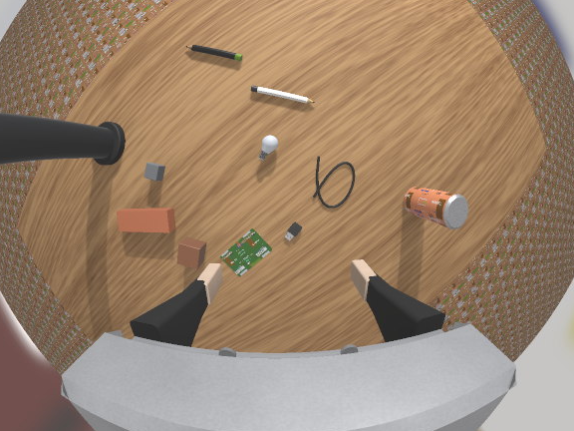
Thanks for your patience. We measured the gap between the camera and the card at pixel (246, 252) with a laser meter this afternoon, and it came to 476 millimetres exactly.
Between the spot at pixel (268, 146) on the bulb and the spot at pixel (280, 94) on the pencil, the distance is 107 millimetres.
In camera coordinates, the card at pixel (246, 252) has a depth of 476 millimetres.
